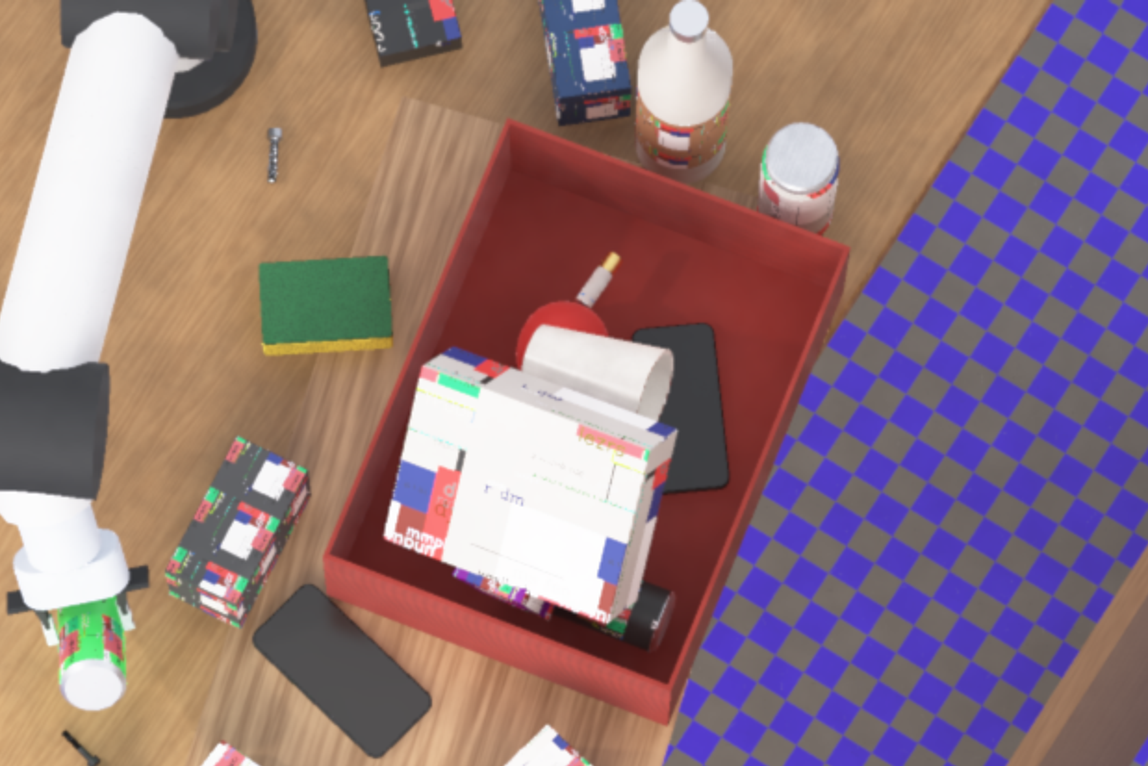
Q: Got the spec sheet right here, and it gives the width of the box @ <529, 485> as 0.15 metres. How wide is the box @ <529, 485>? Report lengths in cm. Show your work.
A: True span = 15.0 cm (from the question)
So the width is 15.0 cm.
